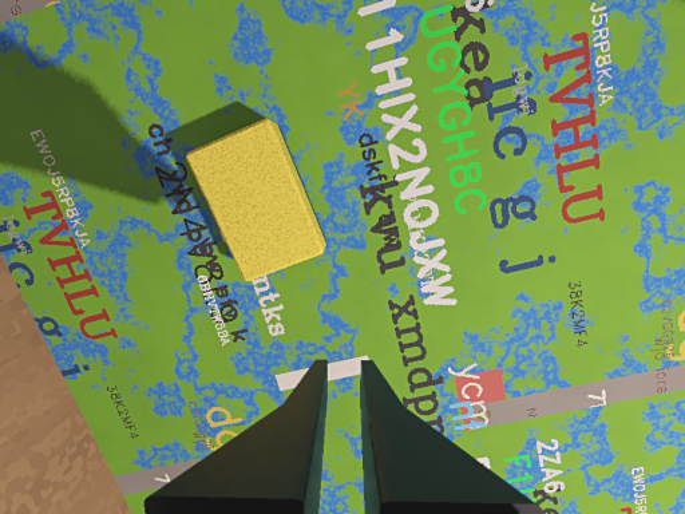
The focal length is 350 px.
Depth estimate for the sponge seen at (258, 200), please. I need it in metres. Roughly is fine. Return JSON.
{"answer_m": 0.21}
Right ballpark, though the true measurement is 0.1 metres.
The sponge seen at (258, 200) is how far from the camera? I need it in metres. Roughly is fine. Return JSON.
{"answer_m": 0.1}
